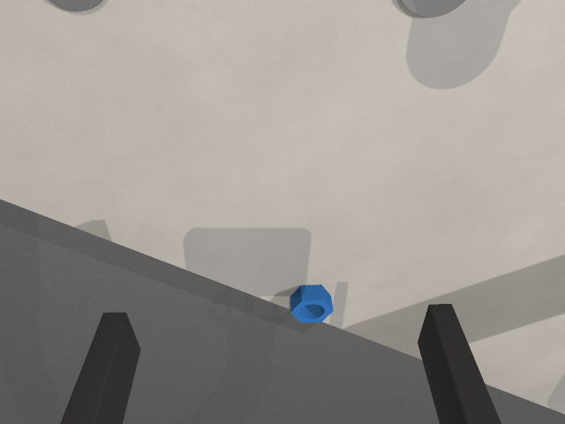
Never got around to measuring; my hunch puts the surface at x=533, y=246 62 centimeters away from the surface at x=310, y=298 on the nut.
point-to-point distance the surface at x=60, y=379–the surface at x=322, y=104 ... 173.5 centimeters
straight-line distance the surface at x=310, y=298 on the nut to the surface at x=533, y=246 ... 11.4 centimeters
